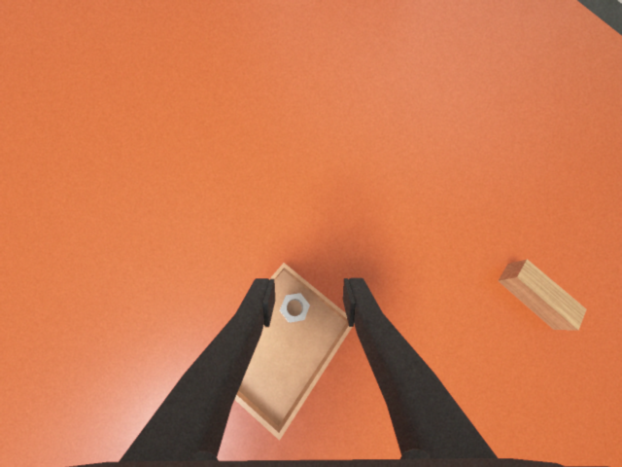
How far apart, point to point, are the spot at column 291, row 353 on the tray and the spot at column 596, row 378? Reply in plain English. Straight-line distance, the spot at column 291, row 353 on the tray to the spot at column 596, row 378: 35.1 cm.
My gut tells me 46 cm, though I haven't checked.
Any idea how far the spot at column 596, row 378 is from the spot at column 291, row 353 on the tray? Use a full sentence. The straight-line distance between the spot at column 291, row 353 on the tray and the spot at column 596, row 378 is 35.1 cm.
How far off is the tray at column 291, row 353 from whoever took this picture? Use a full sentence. The tray at column 291, row 353 has a depth from the camera of 23.6 cm.
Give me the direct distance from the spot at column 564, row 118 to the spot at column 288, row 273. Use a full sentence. In the real scene, the spot at column 564, row 118 and the spot at column 288, row 273 are separated by 56.5 cm, point to point.
